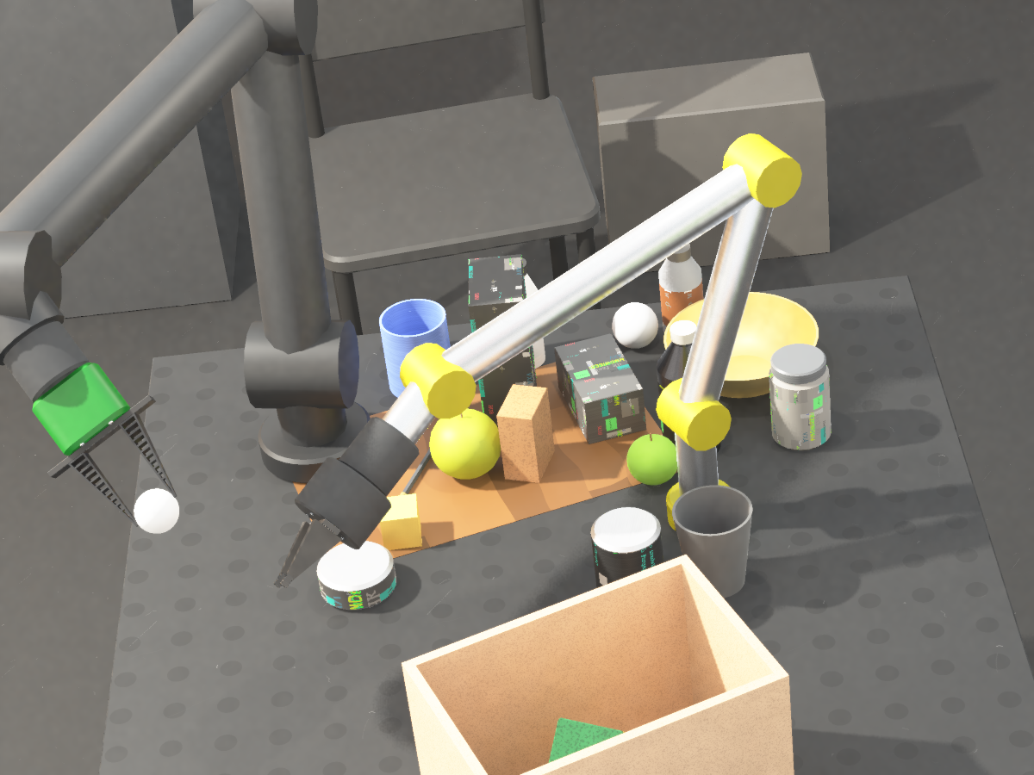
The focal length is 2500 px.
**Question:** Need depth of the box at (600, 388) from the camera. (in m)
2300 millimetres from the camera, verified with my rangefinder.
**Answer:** 2.3 metres

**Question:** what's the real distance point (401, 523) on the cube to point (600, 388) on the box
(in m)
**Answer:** 0.24 metres

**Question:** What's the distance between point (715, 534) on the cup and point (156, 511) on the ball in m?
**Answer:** 0.48 metres

